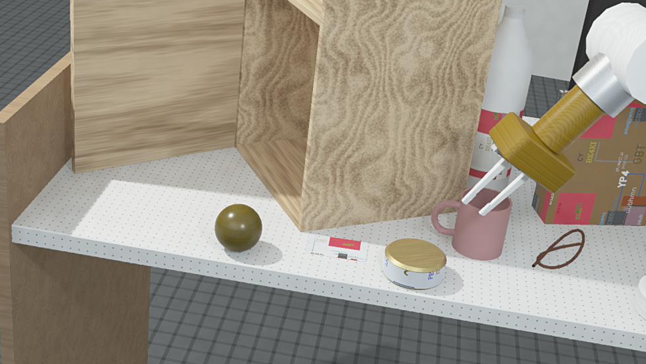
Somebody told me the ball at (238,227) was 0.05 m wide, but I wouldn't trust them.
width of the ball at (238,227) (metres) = 0.06
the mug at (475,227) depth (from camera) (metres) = 1.36
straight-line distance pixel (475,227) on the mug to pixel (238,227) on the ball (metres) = 0.34
